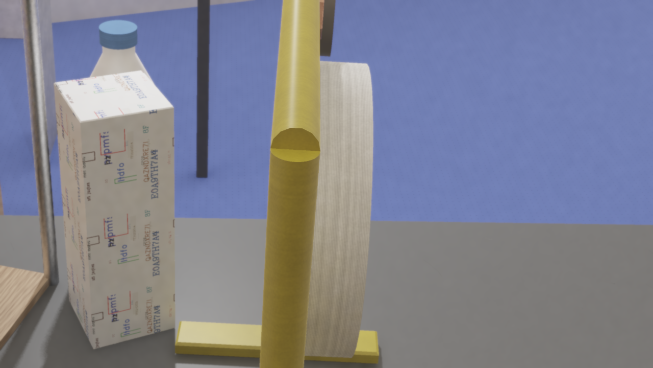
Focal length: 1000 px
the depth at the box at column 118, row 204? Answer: Along the camera's viewing axis, the box at column 118, row 204 is 73.3cm out.
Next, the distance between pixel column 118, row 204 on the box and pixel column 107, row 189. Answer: A straight line from pixel column 118, row 204 on the box to pixel column 107, row 189 would be 1.6cm long.
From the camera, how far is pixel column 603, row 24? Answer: Along the camera's viewing axis, pixel column 603, row 24 is 423.5cm out.
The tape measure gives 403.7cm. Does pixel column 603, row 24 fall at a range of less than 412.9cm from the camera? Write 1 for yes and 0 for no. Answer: 1
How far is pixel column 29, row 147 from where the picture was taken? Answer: In camera coordinates, pixel column 29, row 147 has a depth of 283.9cm.
